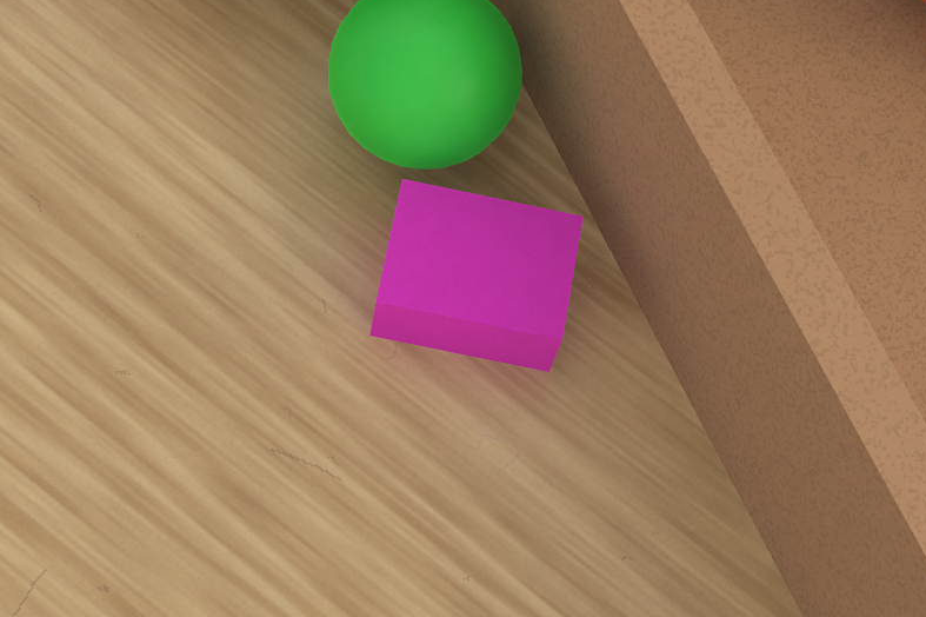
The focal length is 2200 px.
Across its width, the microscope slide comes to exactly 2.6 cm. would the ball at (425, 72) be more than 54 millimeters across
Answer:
no
